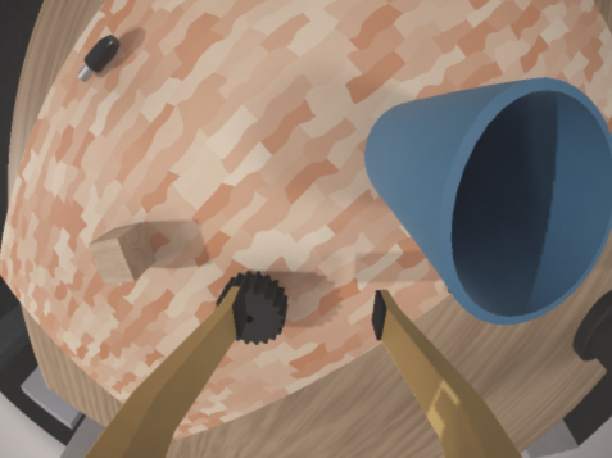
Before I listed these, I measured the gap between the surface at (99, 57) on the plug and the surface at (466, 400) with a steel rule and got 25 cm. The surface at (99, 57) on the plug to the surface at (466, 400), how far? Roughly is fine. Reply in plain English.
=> 25 cm, going by the figure you gave.
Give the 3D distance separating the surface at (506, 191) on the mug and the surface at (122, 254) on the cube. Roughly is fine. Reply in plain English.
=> 21 cm
